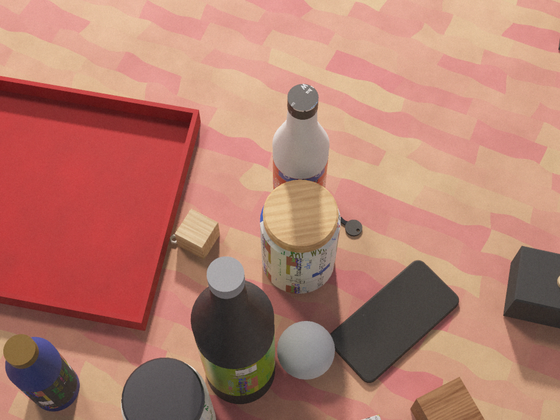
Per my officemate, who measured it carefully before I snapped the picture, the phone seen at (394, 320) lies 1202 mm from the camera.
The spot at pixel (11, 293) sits 1191 mm from the camera.
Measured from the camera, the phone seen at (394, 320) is 1202 mm away.
